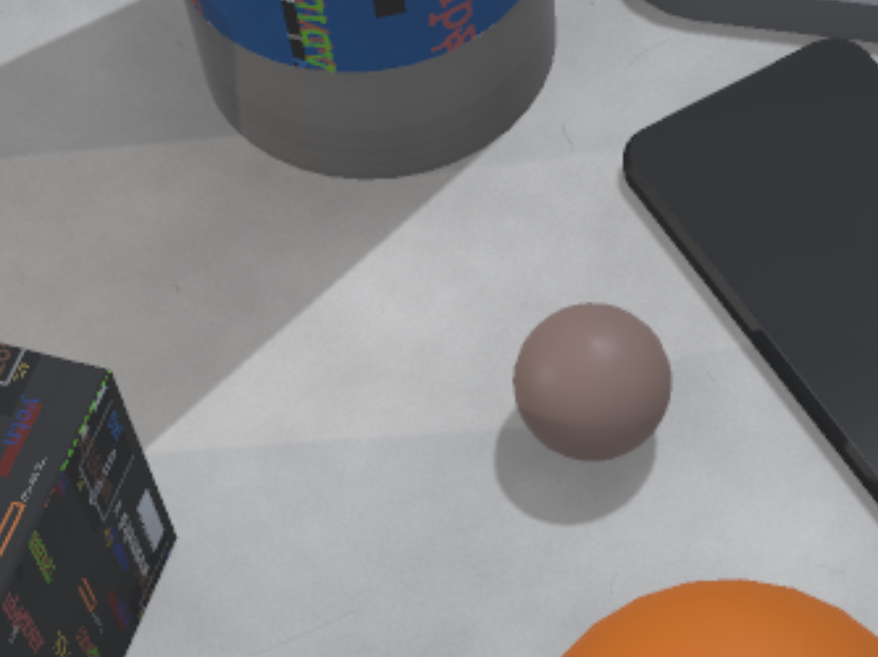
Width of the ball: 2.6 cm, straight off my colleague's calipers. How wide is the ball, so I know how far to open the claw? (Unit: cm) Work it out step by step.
Actual size = 2.6 cm (as stated)
Answer: 2.6 cm
